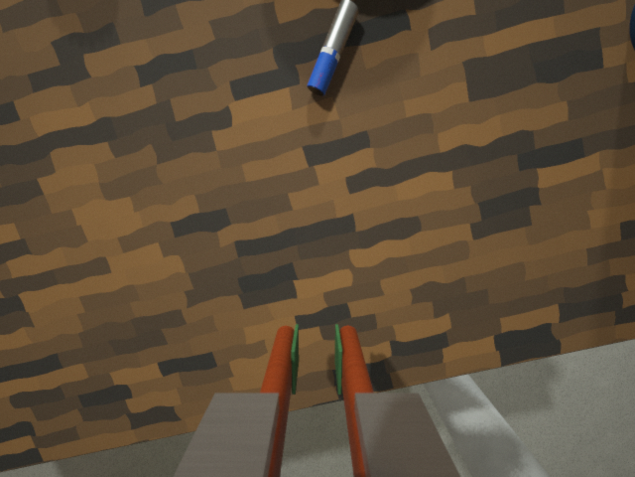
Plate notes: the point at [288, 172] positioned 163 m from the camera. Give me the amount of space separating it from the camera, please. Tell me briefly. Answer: 163 m can't be right. It looks like about 163mm.
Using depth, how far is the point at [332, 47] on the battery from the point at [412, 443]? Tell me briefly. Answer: About 165mm, straight-line.
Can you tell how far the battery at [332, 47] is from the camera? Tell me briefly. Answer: 142mm from the camera.
